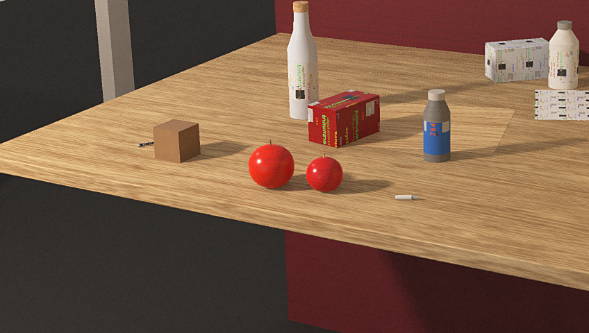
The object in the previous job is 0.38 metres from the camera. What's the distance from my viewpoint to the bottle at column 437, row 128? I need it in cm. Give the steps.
True size: about 4.8 cm
Endpoints: (423, 125), (450, 125)
Apparent size = 450 - 423 = 27 px
Focal length: about 1320 px
Distance = focal length * true size / apparent size = 1320 * 4.8 / 27 = 234.7 cm
